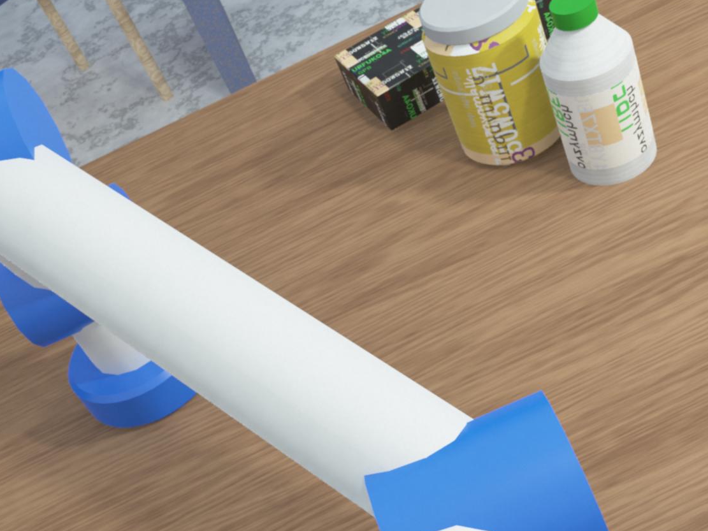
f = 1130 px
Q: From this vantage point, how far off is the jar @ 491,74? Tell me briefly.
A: 79.7 cm from the camera.
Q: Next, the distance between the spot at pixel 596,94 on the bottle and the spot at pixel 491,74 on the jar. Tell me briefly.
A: roughly 8.3 cm
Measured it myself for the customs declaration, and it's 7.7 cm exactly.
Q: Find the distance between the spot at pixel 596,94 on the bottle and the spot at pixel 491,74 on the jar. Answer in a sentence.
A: It comes to 7.7 cm.
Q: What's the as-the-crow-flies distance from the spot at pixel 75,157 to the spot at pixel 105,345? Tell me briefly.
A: Straight line: 165.5 cm.
